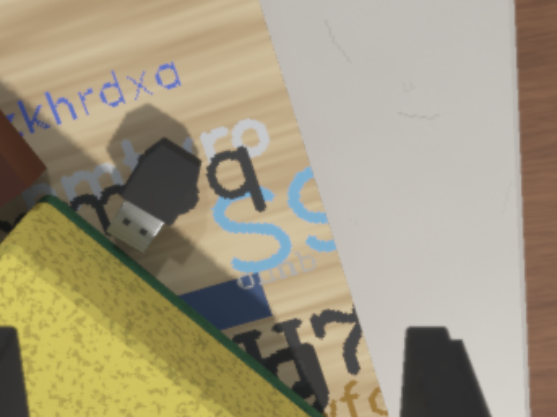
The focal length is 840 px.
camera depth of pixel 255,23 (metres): 0.219
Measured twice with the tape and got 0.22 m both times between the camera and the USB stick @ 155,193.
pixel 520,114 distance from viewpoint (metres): 1.053
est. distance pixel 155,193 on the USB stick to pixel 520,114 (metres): 0.904
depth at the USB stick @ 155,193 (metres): 0.22
